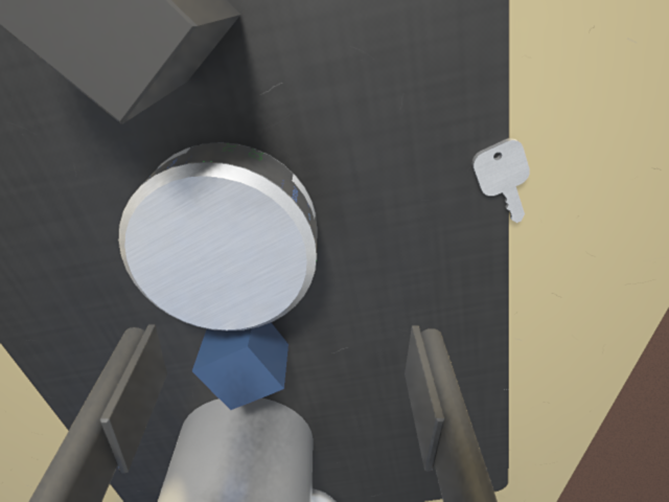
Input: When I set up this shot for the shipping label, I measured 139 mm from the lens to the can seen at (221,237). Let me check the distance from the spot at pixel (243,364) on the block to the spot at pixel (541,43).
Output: Around 150 mm.
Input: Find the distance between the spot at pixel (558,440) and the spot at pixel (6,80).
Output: Around 290 mm.
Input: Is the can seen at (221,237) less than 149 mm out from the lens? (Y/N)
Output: Y.
